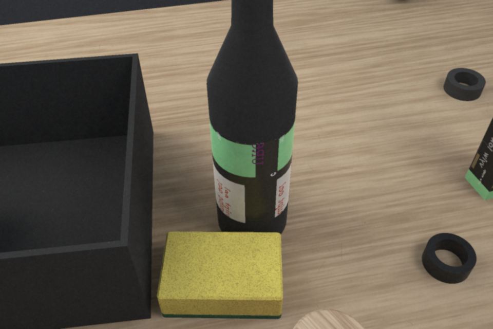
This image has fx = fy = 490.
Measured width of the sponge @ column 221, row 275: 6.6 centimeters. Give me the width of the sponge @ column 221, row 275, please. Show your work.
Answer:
Real size ≈ 6.6 cm (given)
There's nothing to calculate: the width is 6.6 cm.
